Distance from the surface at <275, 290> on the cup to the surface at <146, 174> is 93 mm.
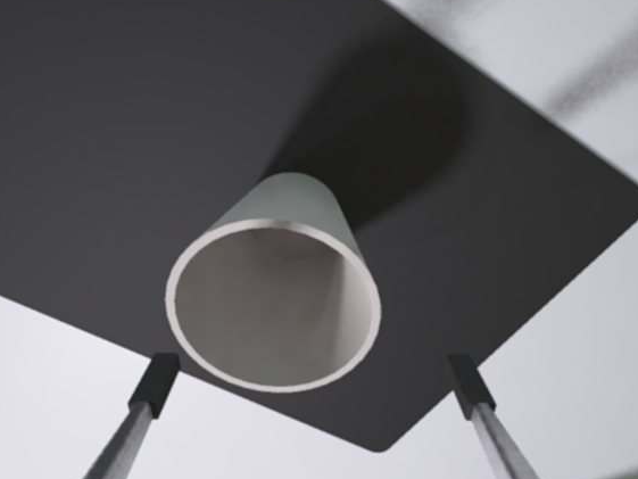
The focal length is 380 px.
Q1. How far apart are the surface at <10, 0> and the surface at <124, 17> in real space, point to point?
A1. I get 50 mm.

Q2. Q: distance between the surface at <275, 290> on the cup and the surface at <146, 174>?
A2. 93 mm

